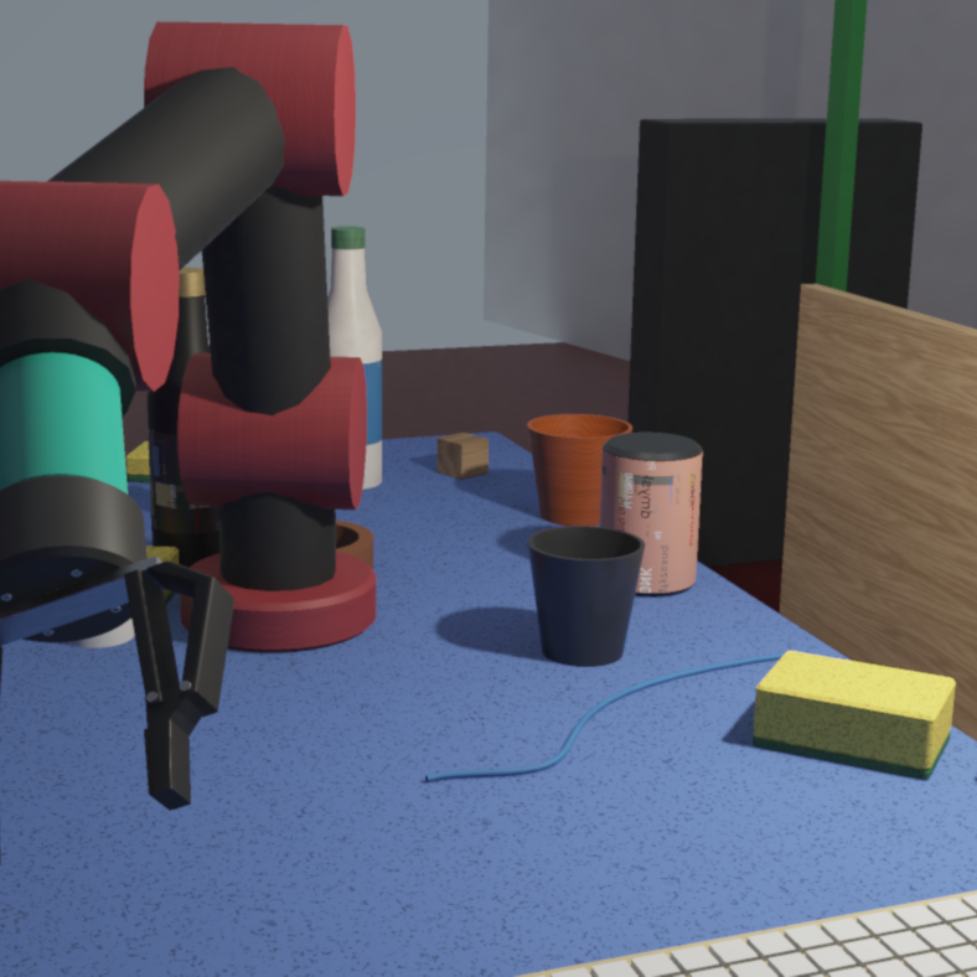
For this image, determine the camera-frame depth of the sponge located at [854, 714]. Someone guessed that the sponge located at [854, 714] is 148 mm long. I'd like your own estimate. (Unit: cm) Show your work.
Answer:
True size ≈ 11.0 cm
Opposite edges: (755, 698), (949, 731)
Size in the image = sqrt((949 - 755)^2 + (731 - 698)^2) = 197 px
Focal length ≈ 1710 px
Distance from the camera = focal length * true size / size in the image = 1710 * 11.0 / 197 = 95.5 cm
